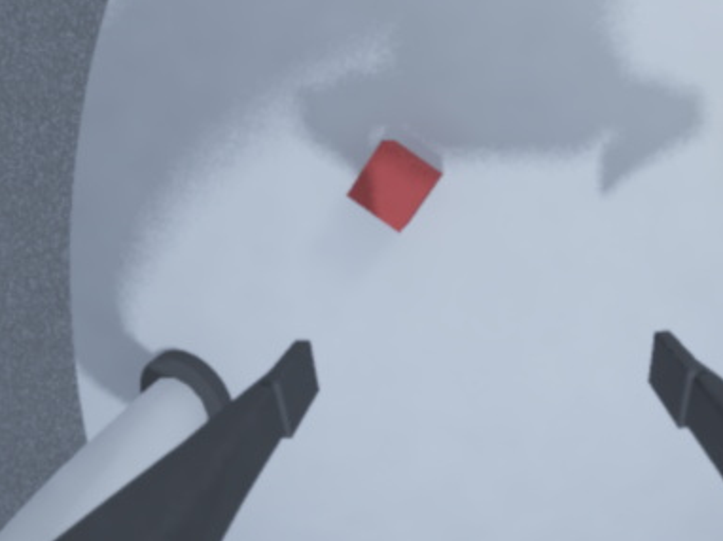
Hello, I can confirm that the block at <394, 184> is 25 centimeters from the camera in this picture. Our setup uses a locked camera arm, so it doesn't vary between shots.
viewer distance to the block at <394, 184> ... 25 centimeters
